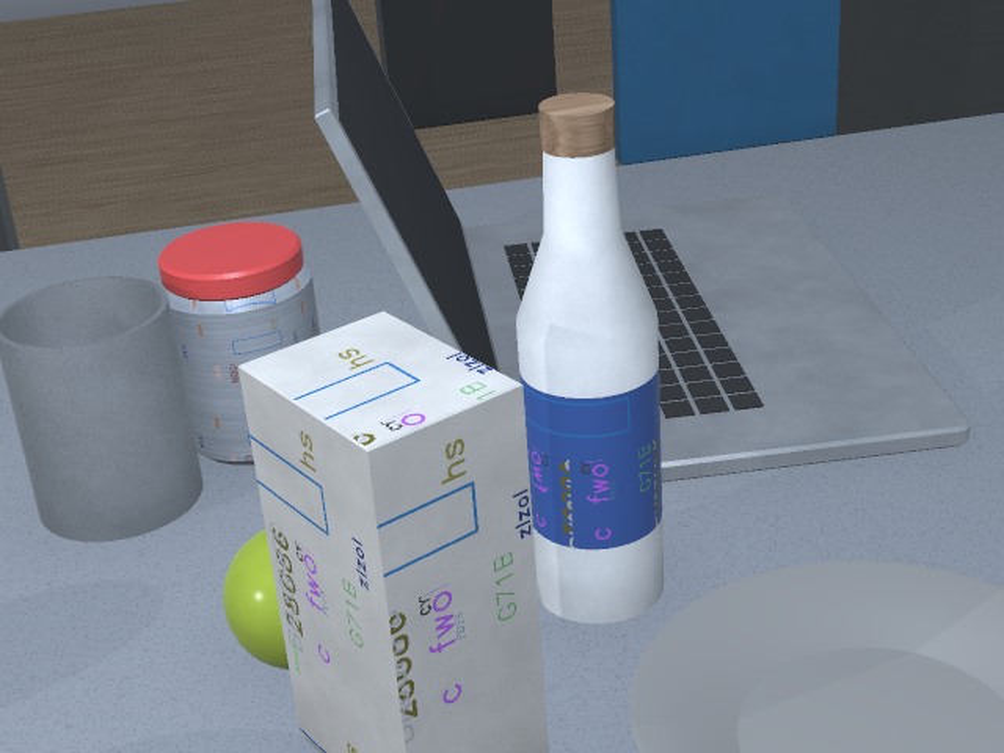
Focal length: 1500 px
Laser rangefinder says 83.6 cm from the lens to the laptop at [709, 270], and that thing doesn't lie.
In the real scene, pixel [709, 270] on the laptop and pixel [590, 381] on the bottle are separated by 32.7 cm, point to point.
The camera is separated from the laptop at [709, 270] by 83.6 cm.
